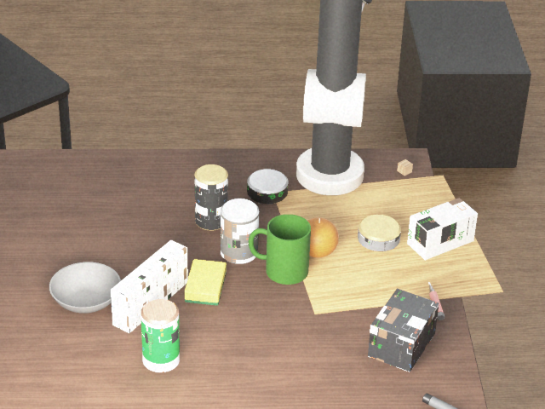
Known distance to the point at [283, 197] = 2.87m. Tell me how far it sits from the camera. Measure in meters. 2.87
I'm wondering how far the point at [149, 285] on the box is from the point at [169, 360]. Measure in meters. 0.16
